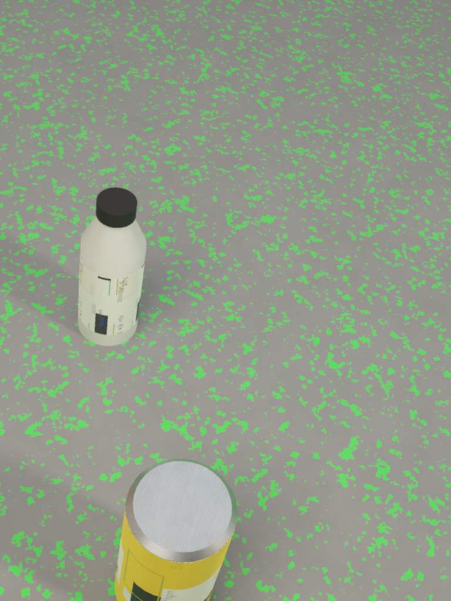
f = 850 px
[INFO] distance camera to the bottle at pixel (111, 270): 641mm
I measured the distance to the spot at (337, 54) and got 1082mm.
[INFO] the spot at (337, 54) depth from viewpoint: 1082mm
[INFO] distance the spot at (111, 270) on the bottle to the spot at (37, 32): 485mm
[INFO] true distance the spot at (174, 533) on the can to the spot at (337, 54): 762mm
